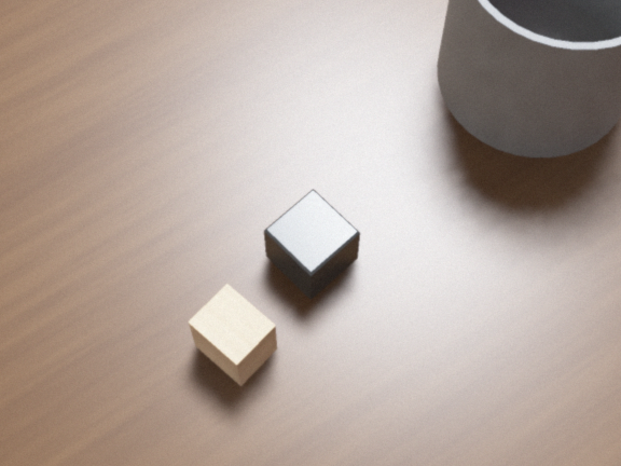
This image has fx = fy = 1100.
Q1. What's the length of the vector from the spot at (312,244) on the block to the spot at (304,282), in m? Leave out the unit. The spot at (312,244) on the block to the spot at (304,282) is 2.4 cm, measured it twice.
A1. 0.024

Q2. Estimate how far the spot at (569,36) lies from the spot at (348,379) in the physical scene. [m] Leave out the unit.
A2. 0.268

